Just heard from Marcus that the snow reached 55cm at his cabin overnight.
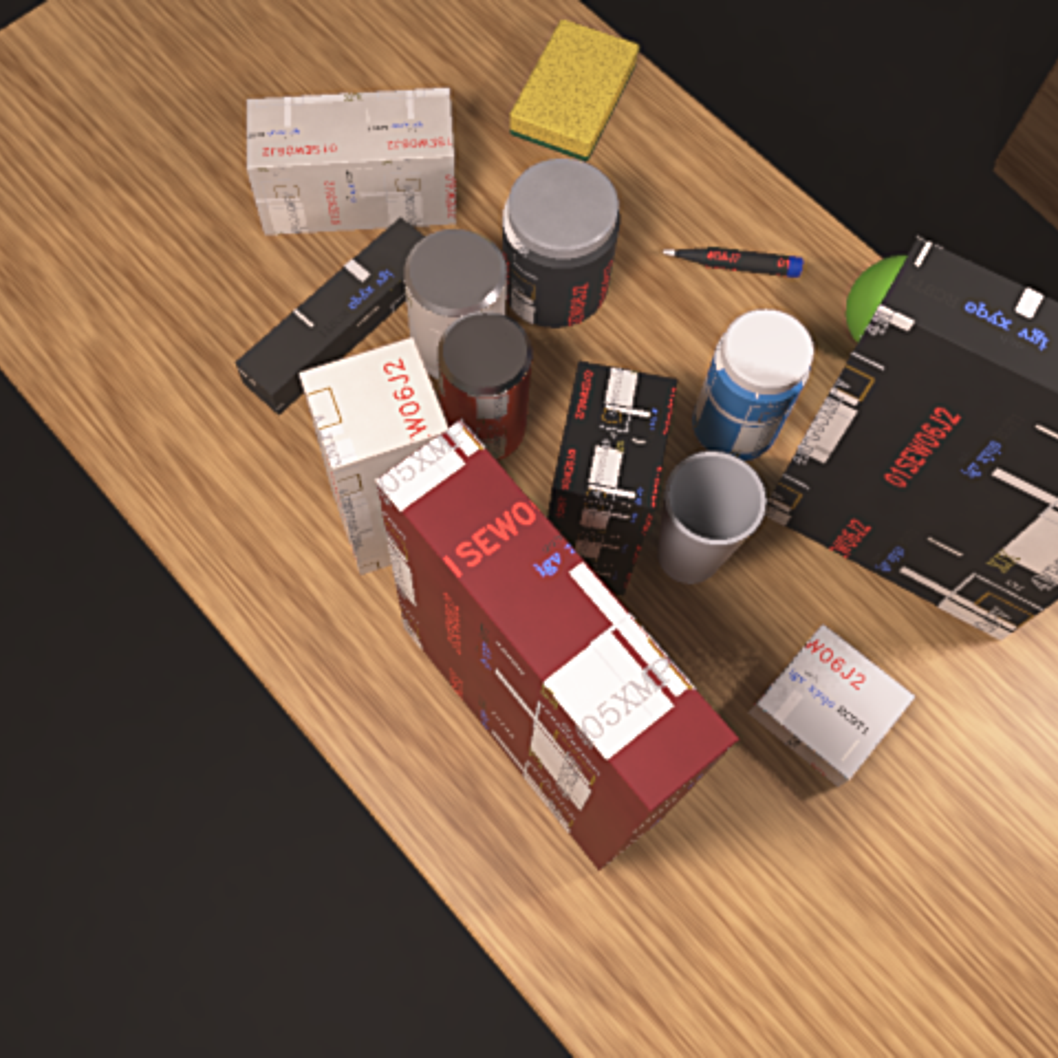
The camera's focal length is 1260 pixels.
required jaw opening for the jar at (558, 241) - 8.3cm.
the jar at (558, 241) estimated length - 12.9cm.
